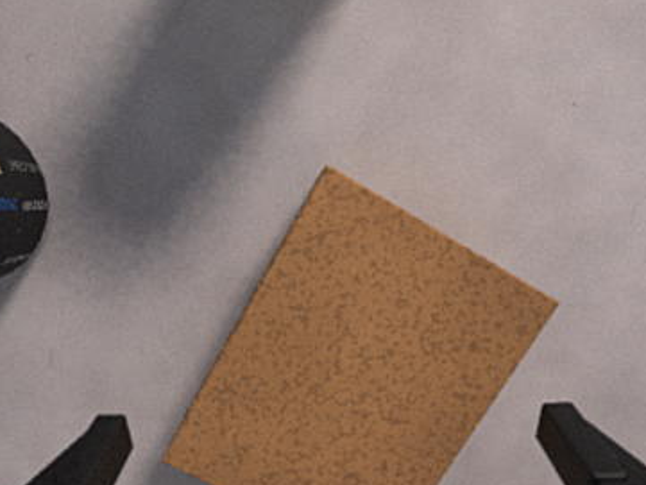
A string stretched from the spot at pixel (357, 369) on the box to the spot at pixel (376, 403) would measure 0.013 meters.
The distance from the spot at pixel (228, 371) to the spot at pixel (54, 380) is 0.096 meters.
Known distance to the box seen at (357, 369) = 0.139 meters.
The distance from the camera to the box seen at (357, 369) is 0.139 meters.
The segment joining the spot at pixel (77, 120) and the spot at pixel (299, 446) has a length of 0.143 meters.
